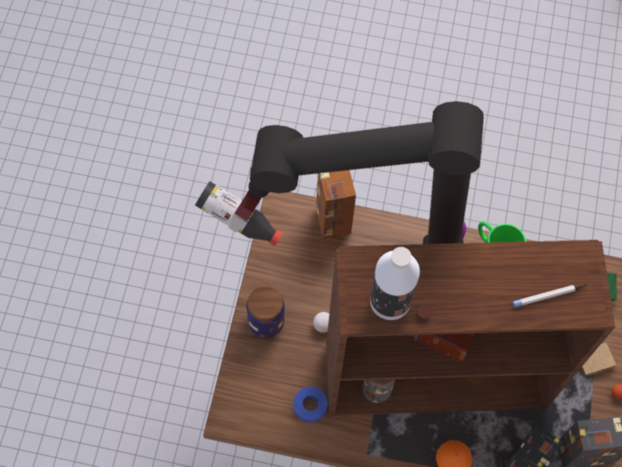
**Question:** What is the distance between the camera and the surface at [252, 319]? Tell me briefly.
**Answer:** About 7.4 feet from the camera.

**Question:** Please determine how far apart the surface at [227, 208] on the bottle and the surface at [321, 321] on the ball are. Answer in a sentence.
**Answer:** The distance is about 1.1 feet.

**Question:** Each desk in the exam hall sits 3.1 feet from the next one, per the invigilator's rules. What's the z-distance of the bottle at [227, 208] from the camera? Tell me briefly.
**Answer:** Close to 7 feet.

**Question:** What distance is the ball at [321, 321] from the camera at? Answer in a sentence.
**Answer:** Its depth is about 7.5 feet.

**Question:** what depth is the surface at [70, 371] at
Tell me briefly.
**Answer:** About 10.3 feet.

